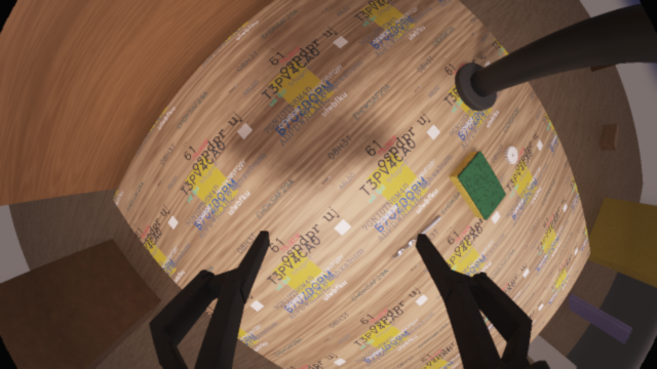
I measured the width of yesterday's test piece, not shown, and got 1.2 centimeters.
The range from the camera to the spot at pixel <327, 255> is 34.2 centimeters.
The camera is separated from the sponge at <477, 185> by 30.7 centimeters.
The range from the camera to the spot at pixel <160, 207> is 33 centimeters.
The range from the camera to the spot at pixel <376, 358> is 36.2 centimeters.
